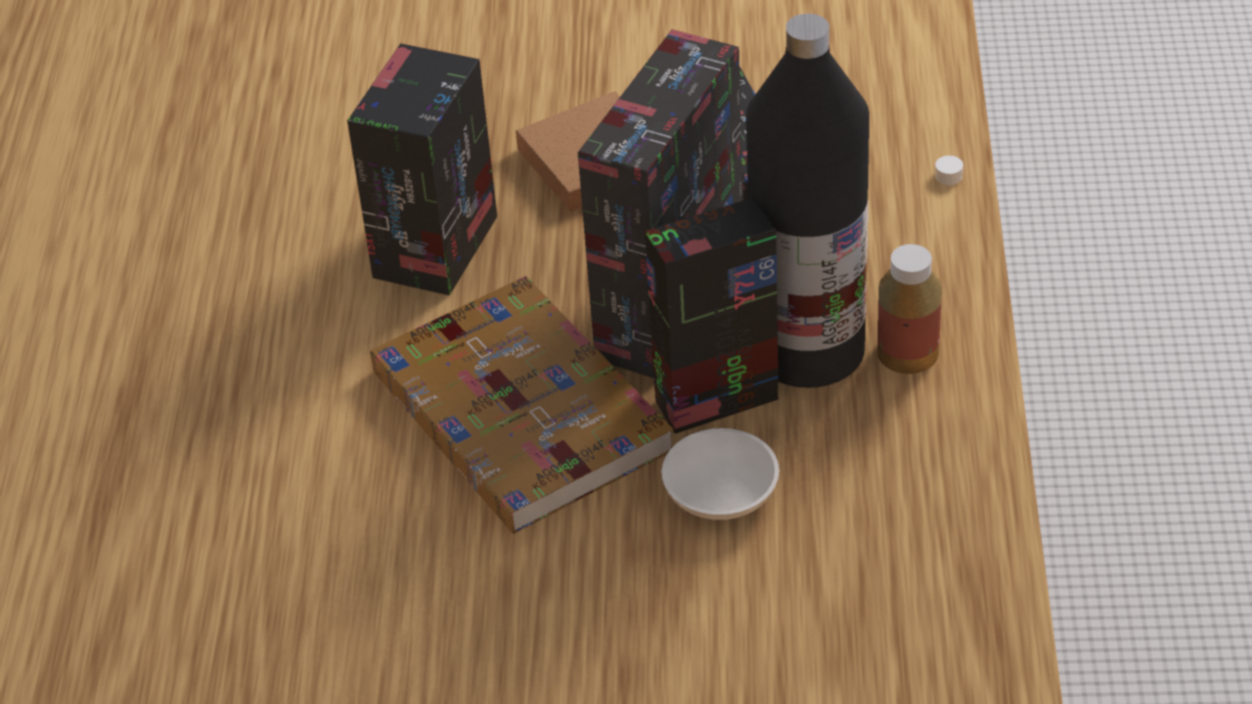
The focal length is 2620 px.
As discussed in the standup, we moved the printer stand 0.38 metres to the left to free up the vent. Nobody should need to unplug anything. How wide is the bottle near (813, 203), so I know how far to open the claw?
Around 0.08 metres
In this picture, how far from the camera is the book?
Around 1.97 metres
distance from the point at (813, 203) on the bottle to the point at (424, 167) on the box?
Around 0.32 metres
